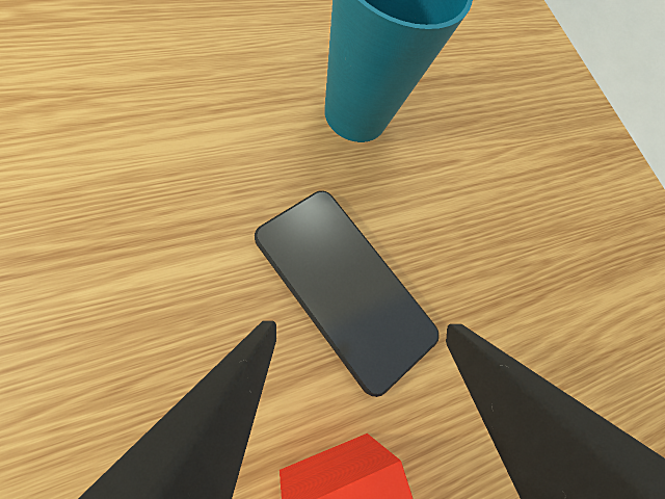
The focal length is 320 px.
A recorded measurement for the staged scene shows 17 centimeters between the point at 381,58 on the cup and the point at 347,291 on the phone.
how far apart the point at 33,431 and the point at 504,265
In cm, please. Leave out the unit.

38

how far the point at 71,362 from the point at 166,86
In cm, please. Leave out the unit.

24

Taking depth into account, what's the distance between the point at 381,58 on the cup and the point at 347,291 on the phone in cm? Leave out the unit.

17

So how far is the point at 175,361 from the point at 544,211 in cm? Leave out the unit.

37

